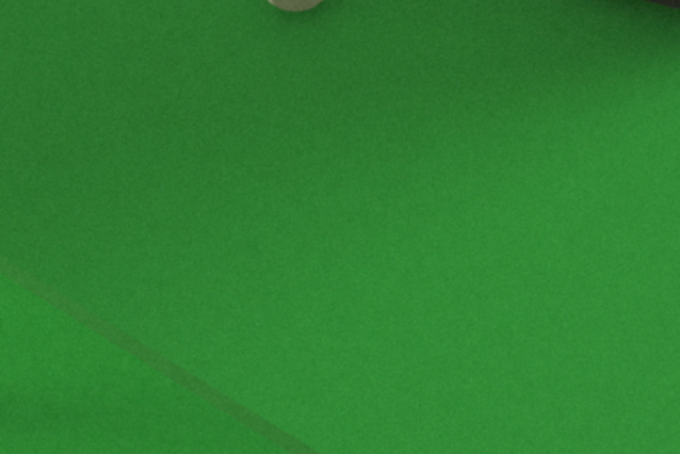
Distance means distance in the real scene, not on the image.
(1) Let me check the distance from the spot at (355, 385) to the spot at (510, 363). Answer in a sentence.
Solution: They're about 0.023 m apart.
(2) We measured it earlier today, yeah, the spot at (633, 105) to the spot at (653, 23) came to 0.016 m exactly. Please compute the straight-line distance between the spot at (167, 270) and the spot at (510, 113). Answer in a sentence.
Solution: It comes to 0.061 m.
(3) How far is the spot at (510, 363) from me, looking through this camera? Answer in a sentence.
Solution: The camera is 0.263 m from the spot at (510, 363).
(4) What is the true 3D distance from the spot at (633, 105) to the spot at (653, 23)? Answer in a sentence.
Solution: I get 0.016 m.
